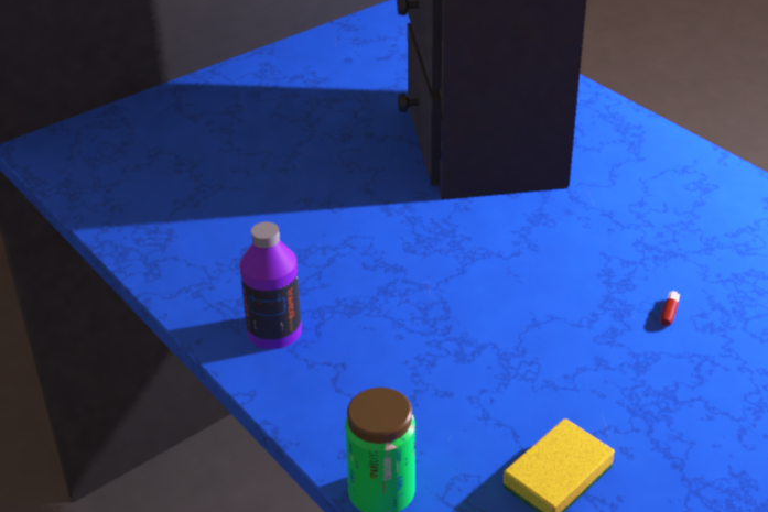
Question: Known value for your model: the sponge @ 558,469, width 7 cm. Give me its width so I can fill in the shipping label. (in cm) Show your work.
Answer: Physical span = 7.0 cm (given)
There's nothing to calculate: the width is 7.0 cm.
